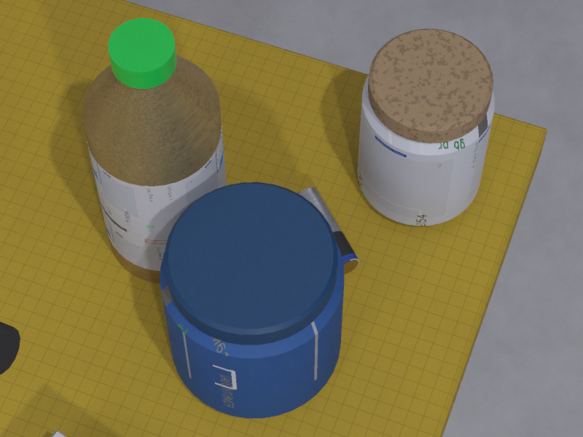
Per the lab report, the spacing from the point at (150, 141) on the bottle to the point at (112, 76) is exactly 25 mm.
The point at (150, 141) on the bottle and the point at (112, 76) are 25 mm apart.
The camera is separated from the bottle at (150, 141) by 519 mm.
